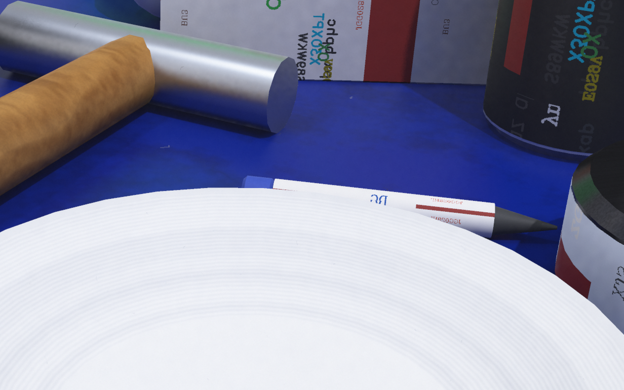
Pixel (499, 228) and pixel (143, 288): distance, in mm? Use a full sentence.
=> Measured in 3D, the distance from pixel (499, 228) to pixel (143, 288) is 110mm.
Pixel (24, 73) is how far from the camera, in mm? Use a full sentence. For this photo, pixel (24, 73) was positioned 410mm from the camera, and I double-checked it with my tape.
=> Pixel (24, 73) has a depth from the camera of 410mm.
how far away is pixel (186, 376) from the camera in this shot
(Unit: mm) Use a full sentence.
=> Along the camera's viewing axis, pixel (186, 376) is 248mm out.
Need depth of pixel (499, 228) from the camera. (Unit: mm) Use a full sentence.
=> In camera coordinates, pixel (499, 228) has a depth of 323mm.
